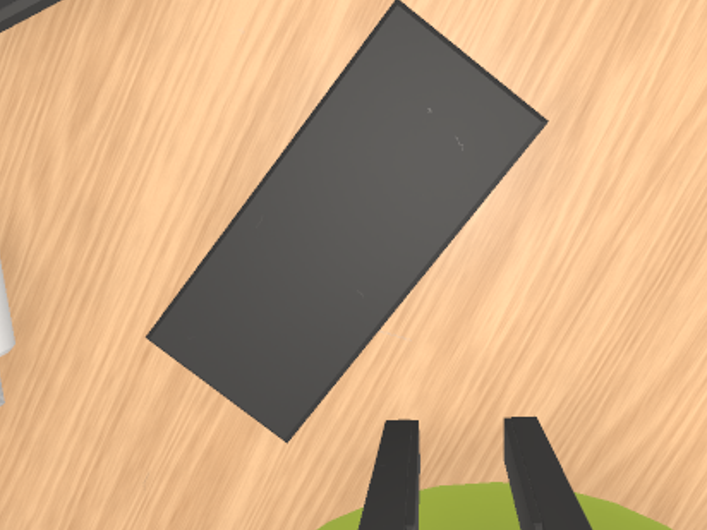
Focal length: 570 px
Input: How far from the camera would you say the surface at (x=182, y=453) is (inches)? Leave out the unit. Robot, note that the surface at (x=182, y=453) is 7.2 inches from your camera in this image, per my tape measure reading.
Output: 7.2
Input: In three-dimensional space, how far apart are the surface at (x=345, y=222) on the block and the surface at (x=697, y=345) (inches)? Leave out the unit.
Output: 4.4
